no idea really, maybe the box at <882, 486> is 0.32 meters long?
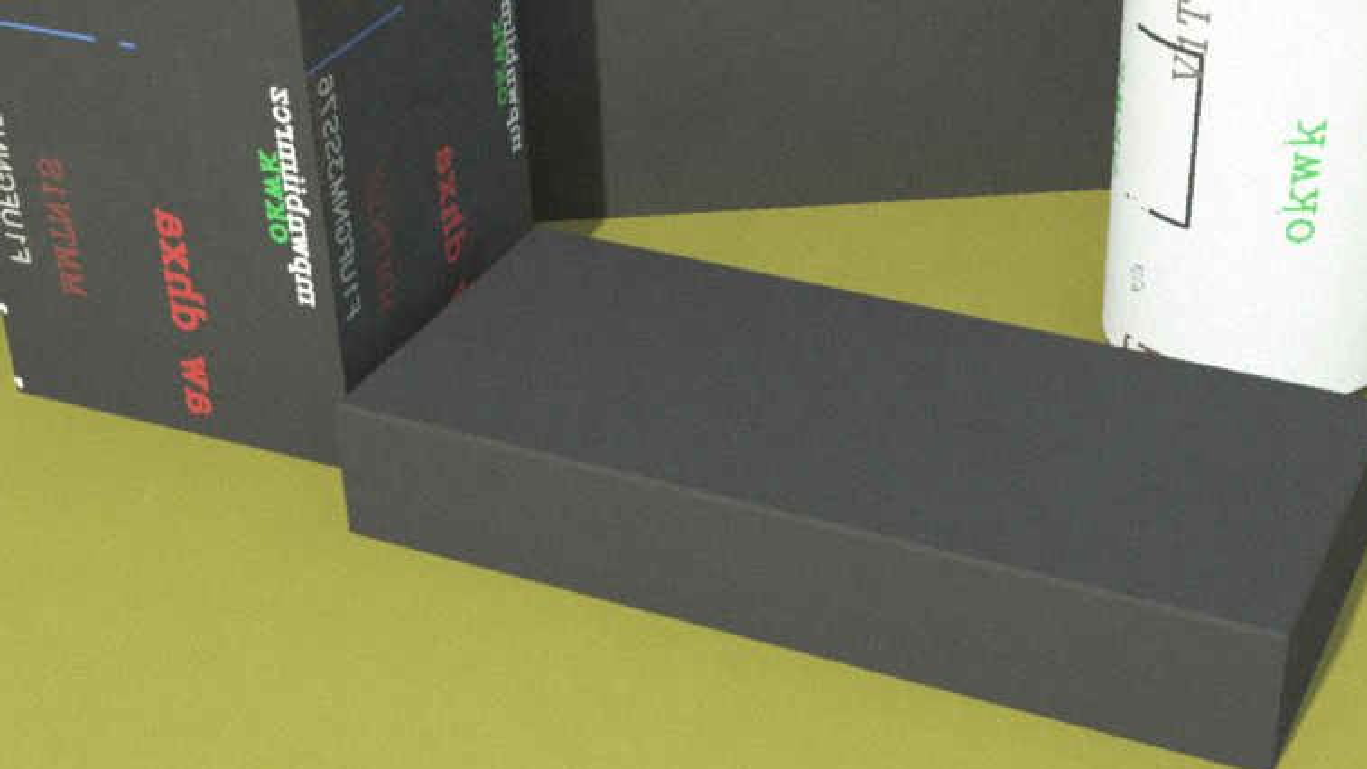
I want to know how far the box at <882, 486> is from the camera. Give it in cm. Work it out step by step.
Real size ≈ 15.4 cm
Edges: (404, 343), (1346, 594)
Size in pixels = √((1346 − 404)² + (594 − 343)²) = 975 px
Focal length ≈ 2440 px
Depth = focal length × real size ÷ size in pixels = 2440 × 15.4 ÷ 975 = 38.5 cm
